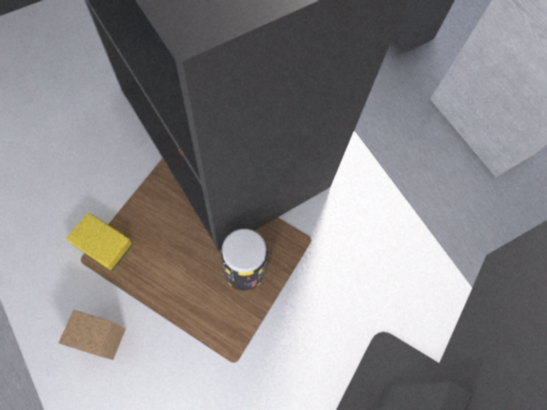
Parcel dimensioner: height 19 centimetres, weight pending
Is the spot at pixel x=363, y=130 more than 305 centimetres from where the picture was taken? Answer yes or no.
no
